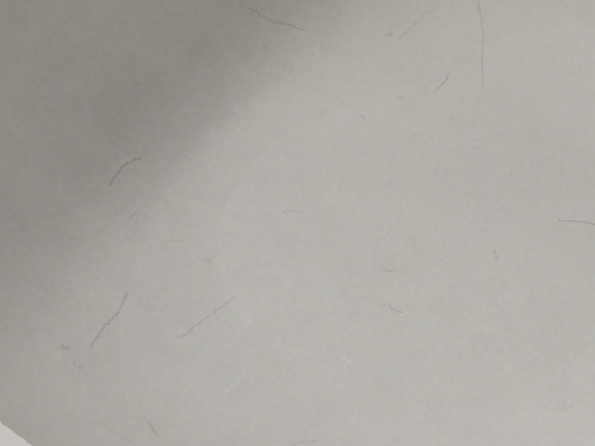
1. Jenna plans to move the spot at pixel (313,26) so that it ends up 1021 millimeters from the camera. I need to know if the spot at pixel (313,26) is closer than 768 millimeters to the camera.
yes
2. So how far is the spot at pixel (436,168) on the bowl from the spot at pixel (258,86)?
Roughly 37 millimeters in a straight line.
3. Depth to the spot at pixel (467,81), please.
Maybe 245 millimeters.
